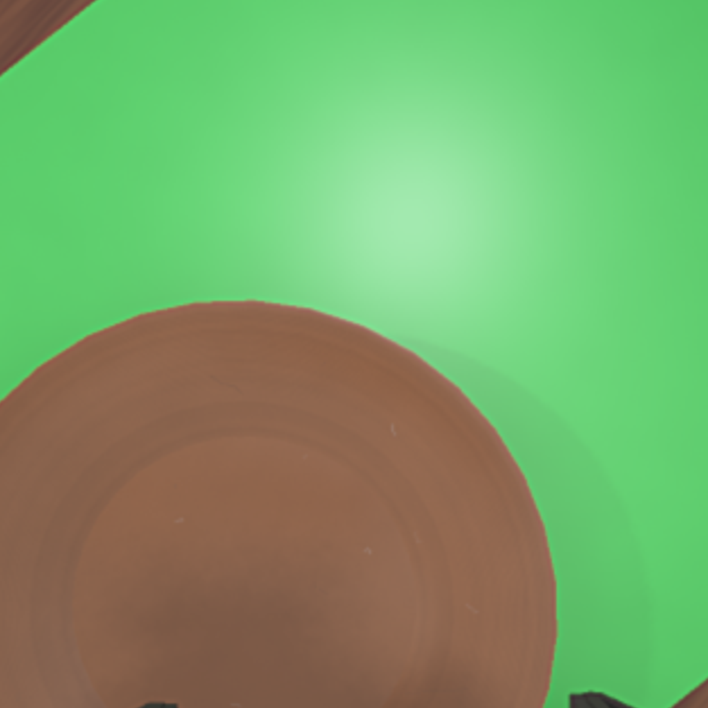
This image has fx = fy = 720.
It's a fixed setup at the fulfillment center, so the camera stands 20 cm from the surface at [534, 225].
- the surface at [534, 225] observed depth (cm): 20
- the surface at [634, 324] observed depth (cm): 20
